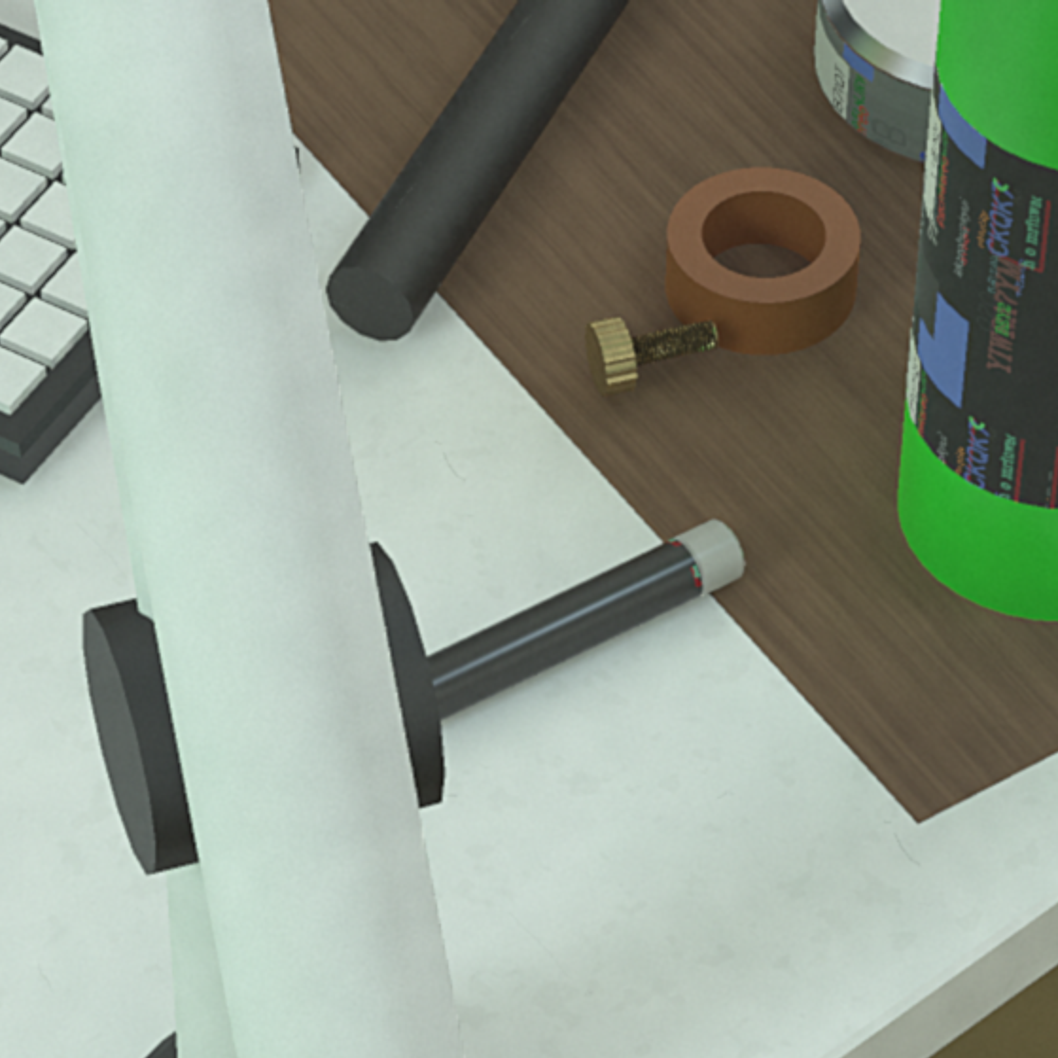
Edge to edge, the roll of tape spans 0.05 m.
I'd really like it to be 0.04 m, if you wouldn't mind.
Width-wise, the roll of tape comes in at 0.05 m.
